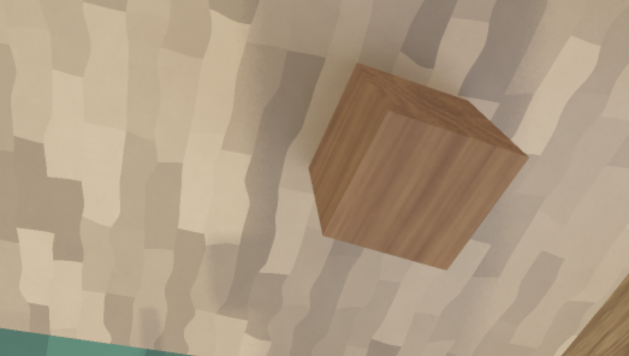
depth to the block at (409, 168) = 164 millimetres.
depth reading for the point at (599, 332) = 599 millimetres.
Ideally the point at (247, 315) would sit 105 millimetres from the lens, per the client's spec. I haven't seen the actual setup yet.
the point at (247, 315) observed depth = 261 millimetres.
